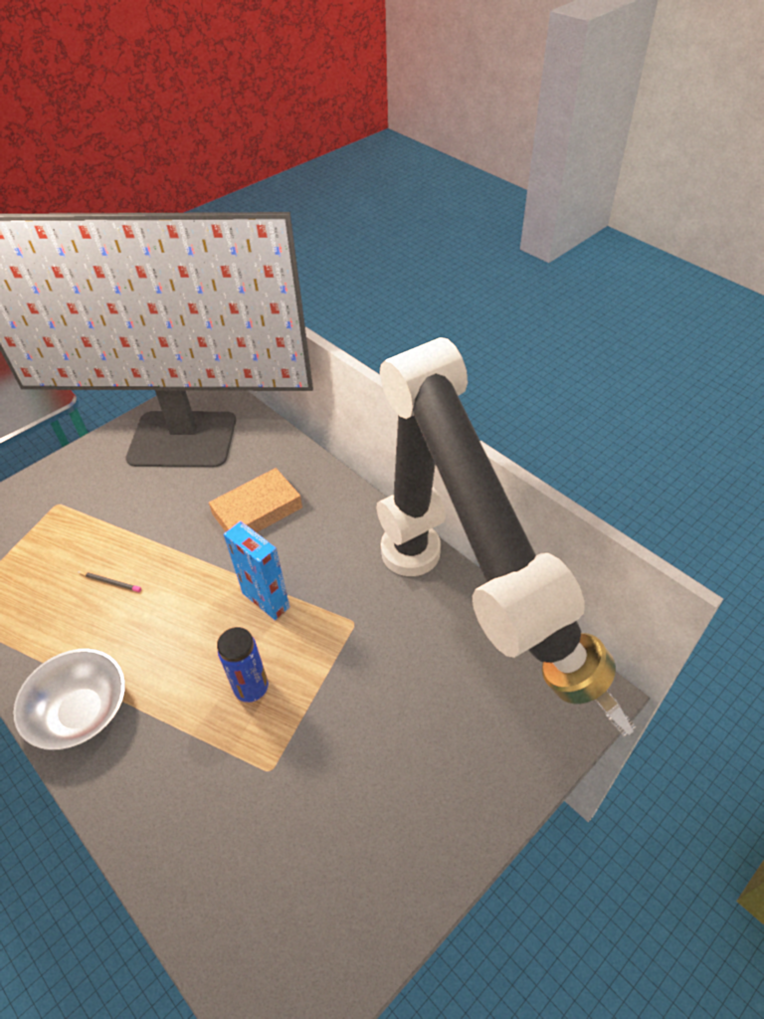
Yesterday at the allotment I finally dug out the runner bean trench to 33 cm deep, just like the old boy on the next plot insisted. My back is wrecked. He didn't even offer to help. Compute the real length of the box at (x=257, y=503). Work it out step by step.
Distance from the camera ≈ 143.5 cm
Opposite edges: (220, 523), (292, 486)
Apparent size = √((292 − 220)² + (523 − 486)²) = 81 px
Focal length ≈ 730 px
Actual size = distance from the camera × apparent size / focal length = 143.5 × 81 / 730 = 15.9 cm
